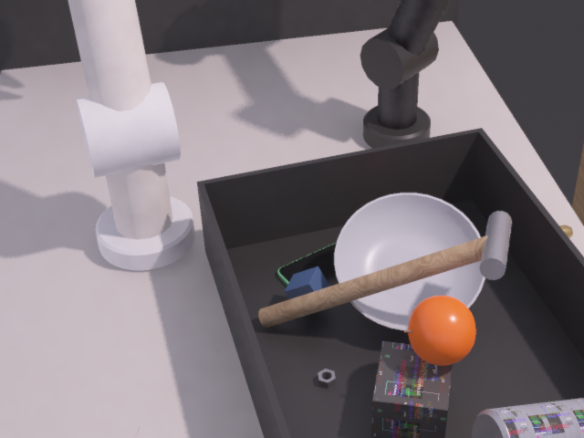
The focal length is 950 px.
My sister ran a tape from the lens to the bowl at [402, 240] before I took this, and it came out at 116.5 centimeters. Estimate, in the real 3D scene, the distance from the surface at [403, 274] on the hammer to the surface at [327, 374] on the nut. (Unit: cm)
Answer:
14.4 centimeters.
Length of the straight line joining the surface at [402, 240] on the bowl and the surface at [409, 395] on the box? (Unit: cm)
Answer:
24.5 centimeters.
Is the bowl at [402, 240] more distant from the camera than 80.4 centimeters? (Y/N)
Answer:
Y.
